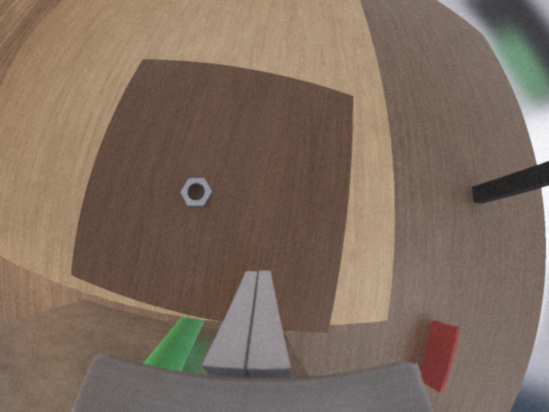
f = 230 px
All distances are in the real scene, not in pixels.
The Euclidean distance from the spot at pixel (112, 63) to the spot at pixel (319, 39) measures 45.7 cm.
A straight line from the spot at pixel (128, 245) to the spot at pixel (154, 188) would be 9.5 cm long.
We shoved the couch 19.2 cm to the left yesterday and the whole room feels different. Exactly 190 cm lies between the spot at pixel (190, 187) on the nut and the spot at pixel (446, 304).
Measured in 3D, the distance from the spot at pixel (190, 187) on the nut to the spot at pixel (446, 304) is 190 cm.
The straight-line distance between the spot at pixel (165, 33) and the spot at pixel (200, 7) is 12.9 cm.
